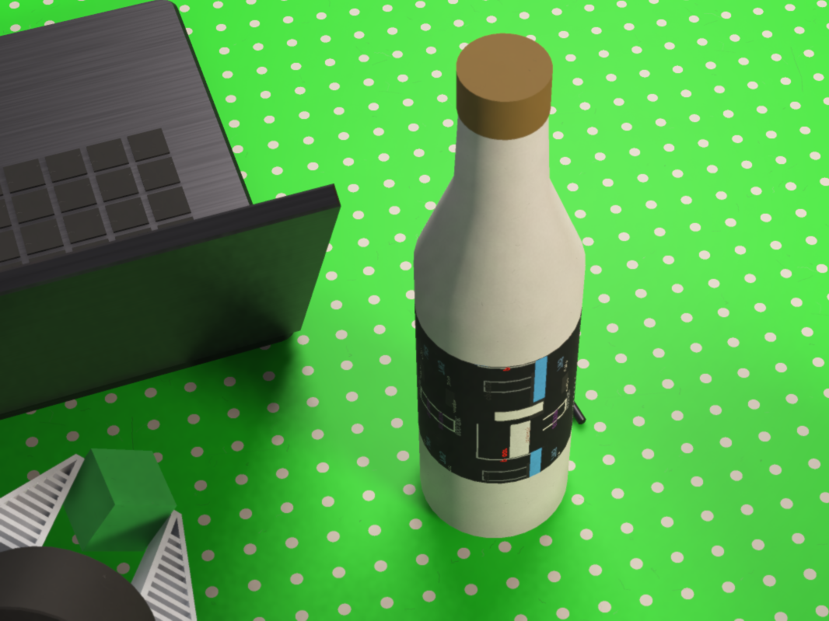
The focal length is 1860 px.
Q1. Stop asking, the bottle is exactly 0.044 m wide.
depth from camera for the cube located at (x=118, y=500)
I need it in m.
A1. 0.468 m

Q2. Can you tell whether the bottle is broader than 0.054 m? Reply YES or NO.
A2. NO

